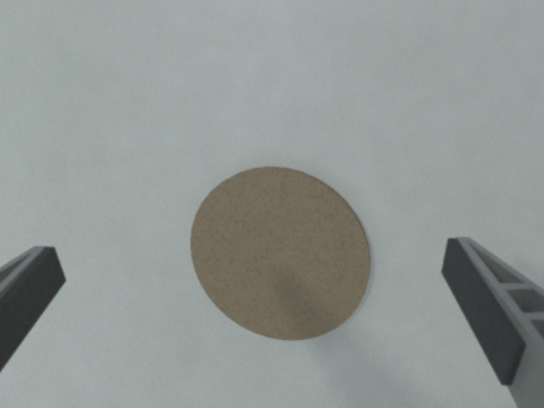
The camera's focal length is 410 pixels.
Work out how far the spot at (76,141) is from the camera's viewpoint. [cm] 20.7 centimetres
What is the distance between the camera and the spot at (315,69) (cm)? 16.2 centimetres
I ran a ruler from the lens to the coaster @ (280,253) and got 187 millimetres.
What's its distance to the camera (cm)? 18.7 centimetres
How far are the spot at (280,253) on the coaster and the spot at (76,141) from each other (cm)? 11.5 centimetres
